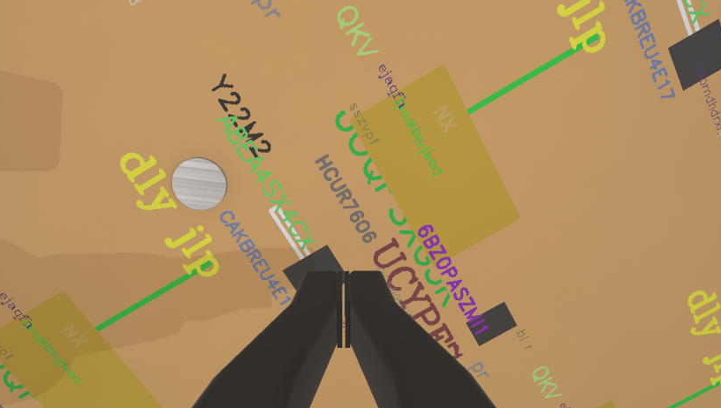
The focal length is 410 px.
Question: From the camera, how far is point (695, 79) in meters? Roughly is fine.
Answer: approximately 0.15 m

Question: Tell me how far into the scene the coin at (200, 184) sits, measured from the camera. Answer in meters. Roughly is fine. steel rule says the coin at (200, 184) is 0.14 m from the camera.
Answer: 0.14 m

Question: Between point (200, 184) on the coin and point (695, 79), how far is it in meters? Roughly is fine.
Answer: approximately 0.18 m

